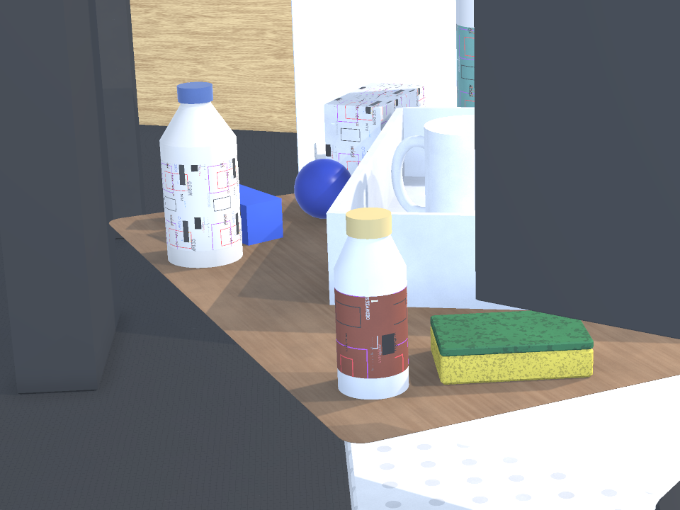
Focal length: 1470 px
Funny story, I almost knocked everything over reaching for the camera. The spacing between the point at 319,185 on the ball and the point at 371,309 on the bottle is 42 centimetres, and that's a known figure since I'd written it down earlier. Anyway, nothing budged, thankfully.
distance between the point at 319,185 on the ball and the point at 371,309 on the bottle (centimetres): 42
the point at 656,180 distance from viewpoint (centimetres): 82.3
